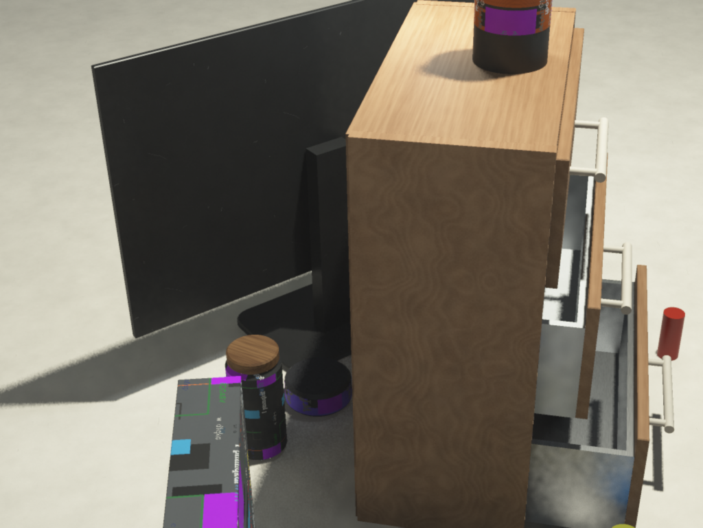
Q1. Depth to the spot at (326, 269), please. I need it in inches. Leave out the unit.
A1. 57.3

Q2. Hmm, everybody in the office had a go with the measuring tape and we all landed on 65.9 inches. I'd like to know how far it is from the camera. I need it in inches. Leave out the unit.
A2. 65.9

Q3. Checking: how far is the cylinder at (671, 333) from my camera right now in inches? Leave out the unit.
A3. 64.6

